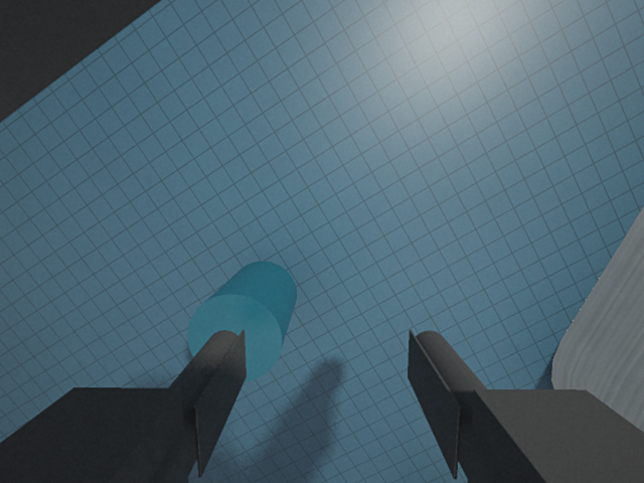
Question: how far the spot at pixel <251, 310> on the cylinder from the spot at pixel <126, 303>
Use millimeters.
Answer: around 104 millimetres

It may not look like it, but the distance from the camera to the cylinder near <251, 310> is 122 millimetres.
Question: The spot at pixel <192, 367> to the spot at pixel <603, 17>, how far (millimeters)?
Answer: around 234 millimetres

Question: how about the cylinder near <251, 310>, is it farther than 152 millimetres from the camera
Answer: no

